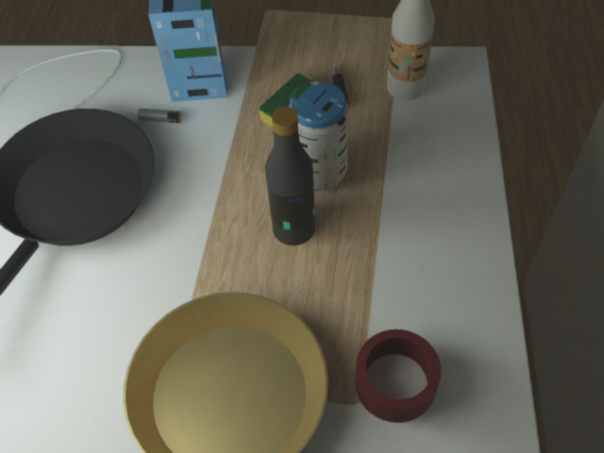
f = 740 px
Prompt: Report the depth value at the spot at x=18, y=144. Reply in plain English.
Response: Measured from the camera, the spot at x=18, y=144 is 1093 millimetres away.

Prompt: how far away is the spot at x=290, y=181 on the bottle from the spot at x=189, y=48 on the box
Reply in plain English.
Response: Straight-line distance, the spot at x=189, y=48 on the box to the spot at x=290, y=181 on the bottle: 315 millimetres.

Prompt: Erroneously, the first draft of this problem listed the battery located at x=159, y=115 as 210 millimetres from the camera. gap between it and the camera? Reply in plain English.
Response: The camera sees the battery located at x=159, y=115 at a depth of 1138 millimetres.

